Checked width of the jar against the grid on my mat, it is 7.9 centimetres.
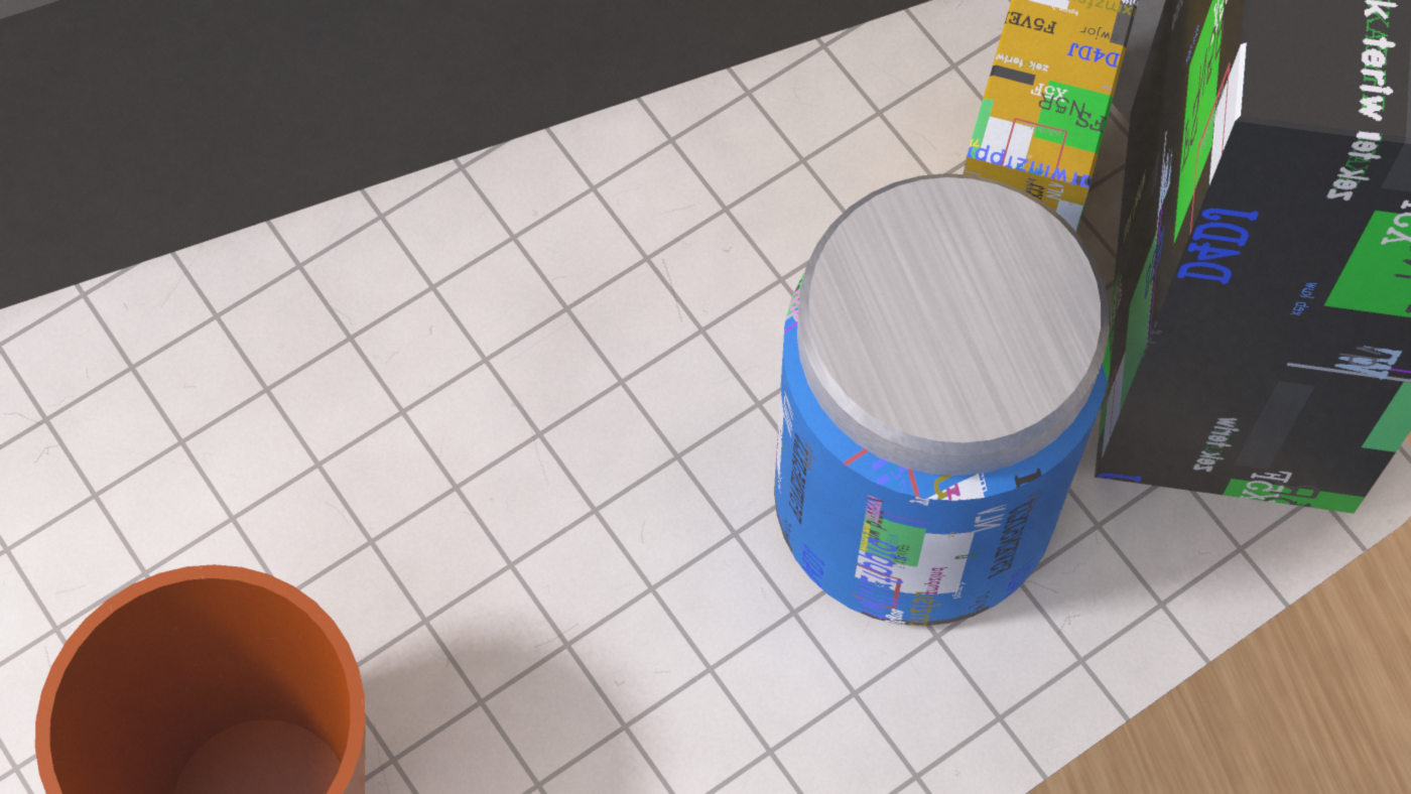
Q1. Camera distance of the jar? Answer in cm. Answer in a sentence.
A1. The depth is 59.7 centimetres.

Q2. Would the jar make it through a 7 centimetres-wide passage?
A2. No

